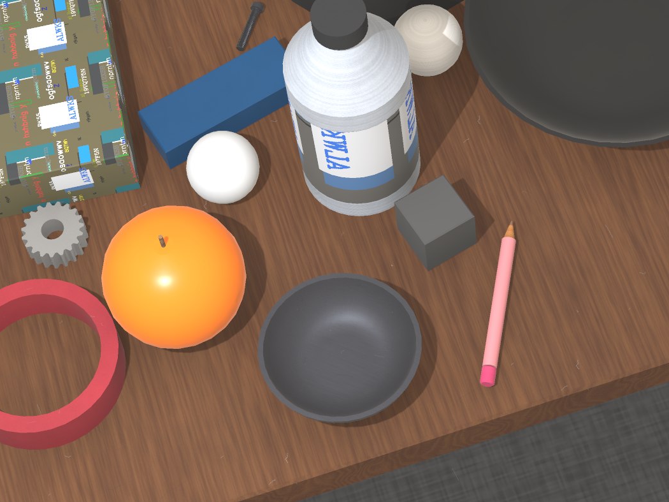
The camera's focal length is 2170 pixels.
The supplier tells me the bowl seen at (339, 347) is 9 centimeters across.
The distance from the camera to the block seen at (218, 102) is 128 centimeters.
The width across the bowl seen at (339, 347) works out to 9 centimeters.
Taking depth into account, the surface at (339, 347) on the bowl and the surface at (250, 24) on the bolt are 23 centimeters apart.
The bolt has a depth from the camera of 132 centimeters.
